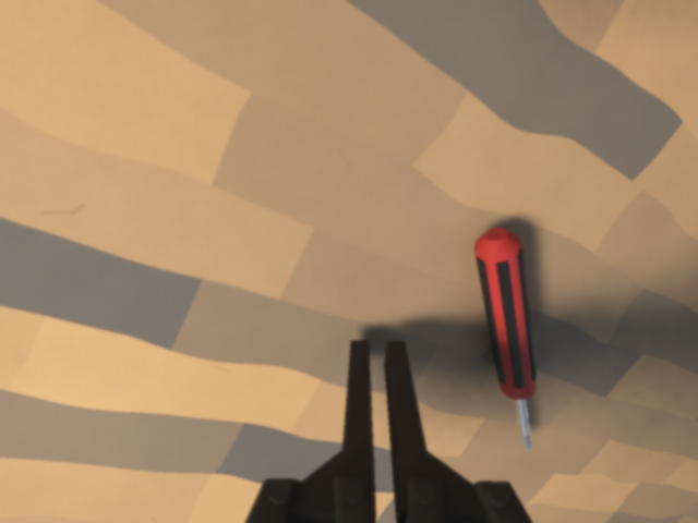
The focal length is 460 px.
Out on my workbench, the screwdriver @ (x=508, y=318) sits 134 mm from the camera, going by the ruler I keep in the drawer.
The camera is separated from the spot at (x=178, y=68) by 90 mm.
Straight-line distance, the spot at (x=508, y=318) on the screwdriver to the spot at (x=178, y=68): 107 mm.
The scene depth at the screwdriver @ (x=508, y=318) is 134 mm.
